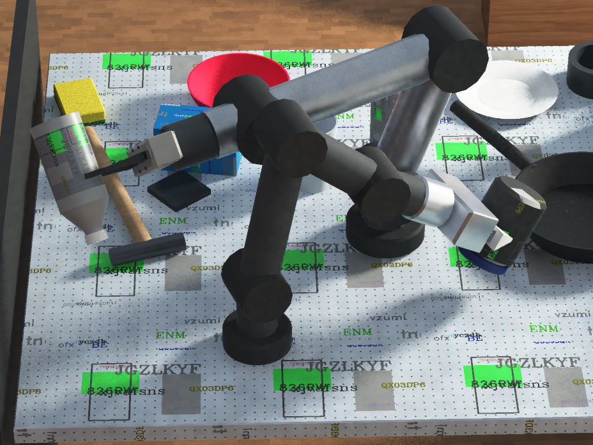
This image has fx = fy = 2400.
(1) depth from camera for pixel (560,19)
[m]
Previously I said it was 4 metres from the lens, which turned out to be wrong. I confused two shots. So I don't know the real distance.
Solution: 5.12
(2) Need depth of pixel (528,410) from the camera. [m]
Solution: 3.25
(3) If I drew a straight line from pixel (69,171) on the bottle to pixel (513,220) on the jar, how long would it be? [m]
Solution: 0.63
